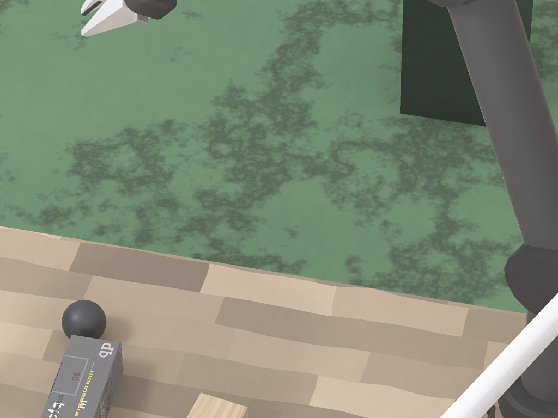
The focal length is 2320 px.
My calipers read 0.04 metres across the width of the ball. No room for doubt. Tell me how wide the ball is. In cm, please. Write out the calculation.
Physical size = 4.0 cm, as given
So the width is 4.0 cm.
